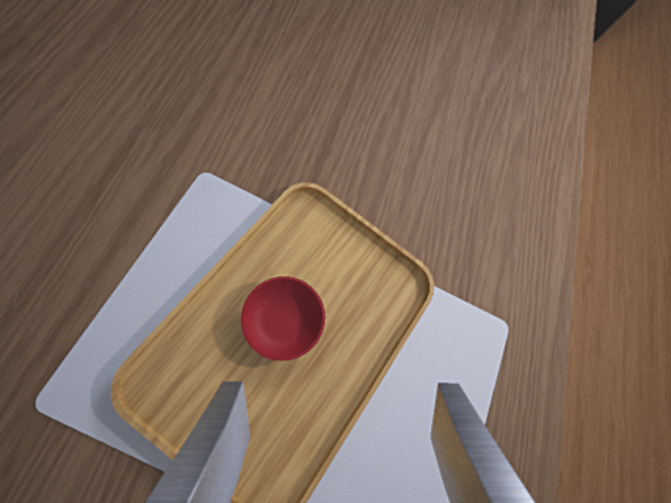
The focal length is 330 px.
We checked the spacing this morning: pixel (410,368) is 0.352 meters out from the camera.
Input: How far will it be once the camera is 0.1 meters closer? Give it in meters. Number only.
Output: 0.252
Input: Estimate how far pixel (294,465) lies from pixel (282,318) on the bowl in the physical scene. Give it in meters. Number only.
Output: 0.133
